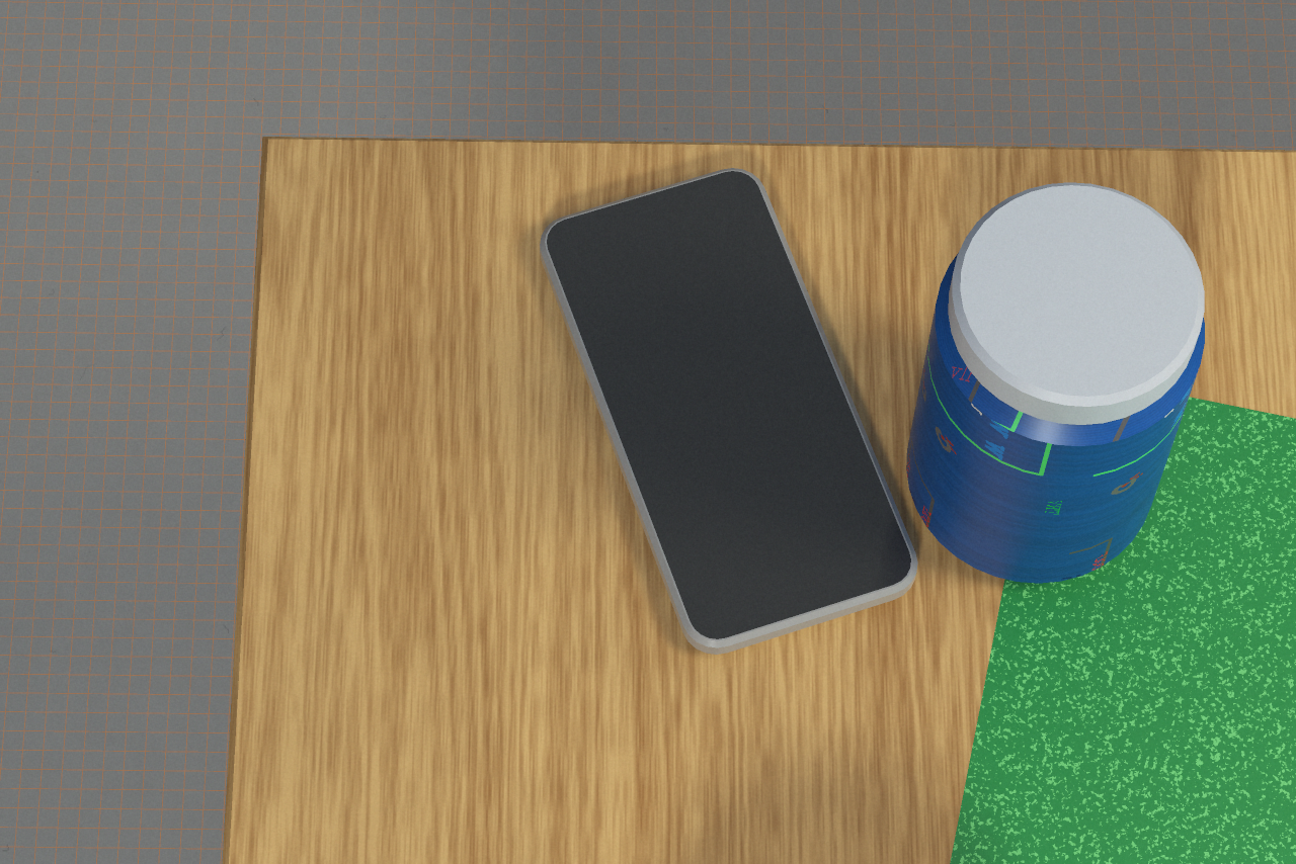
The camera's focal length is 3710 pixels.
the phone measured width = 71 millimeters
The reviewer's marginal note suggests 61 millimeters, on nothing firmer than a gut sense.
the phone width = 71 millimeters
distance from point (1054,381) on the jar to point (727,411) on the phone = 143 millimeters
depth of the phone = 1082 millimeters
